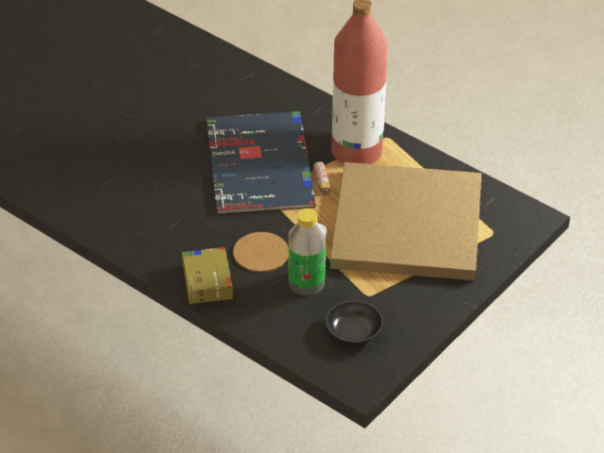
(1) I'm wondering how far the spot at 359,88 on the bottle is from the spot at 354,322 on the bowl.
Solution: approx. 0.41 m
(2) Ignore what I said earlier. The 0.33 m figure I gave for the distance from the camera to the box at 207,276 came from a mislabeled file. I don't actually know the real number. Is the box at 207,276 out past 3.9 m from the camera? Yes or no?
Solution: no
